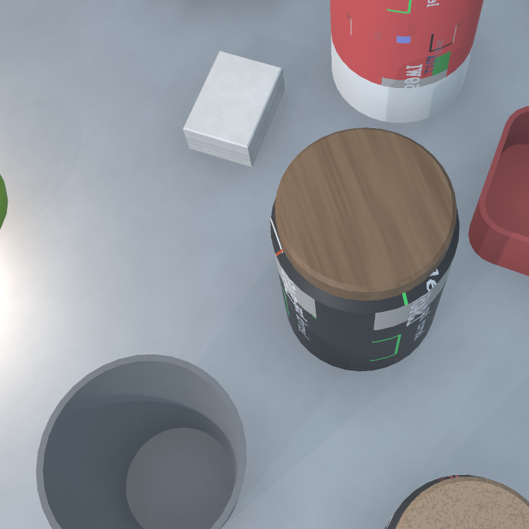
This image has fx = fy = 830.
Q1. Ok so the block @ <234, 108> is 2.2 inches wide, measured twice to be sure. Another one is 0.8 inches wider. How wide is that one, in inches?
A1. 3 inches.

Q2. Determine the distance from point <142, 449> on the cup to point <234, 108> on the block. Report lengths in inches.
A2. 9.6 inches.

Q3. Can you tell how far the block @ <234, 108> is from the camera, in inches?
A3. 23.6 inches.

